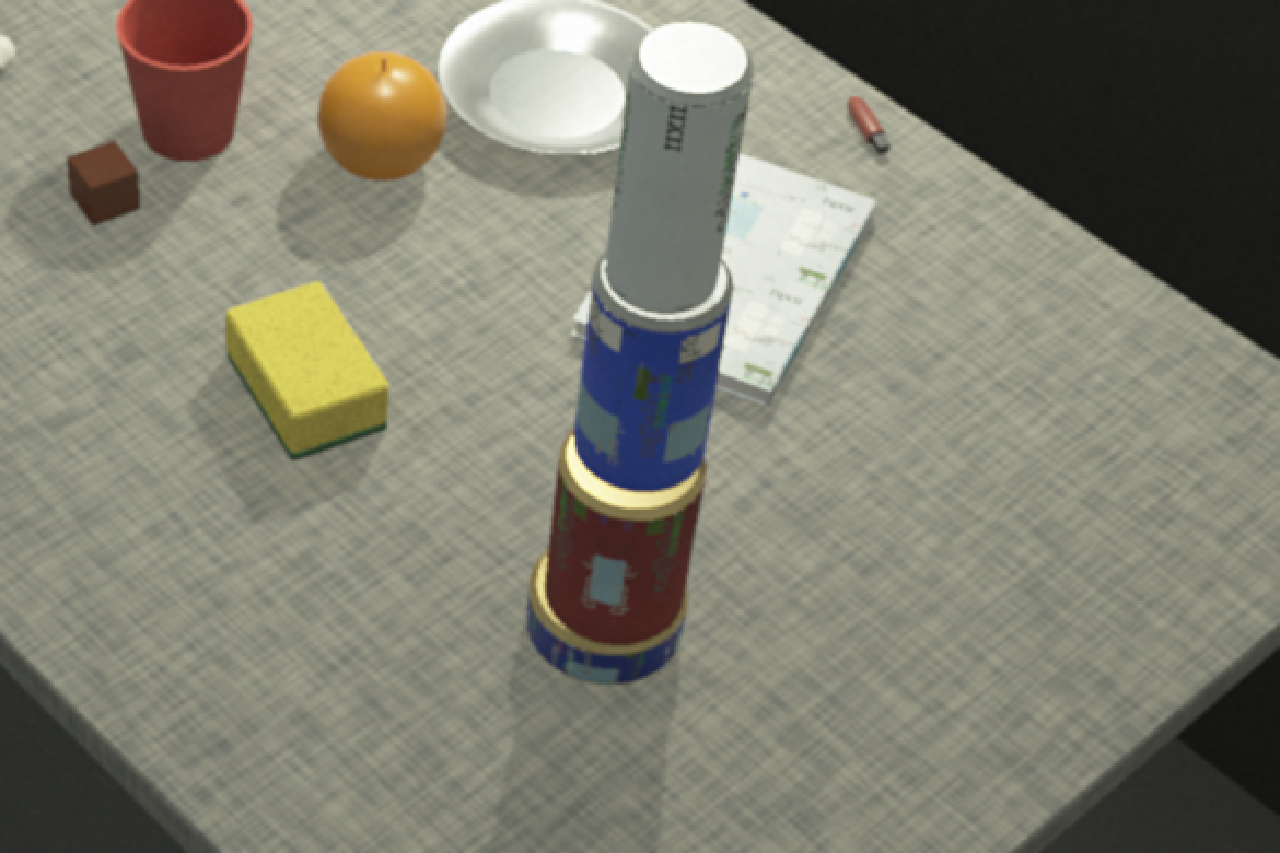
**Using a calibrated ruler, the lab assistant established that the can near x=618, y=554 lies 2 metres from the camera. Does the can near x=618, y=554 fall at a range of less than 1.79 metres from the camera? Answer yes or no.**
no

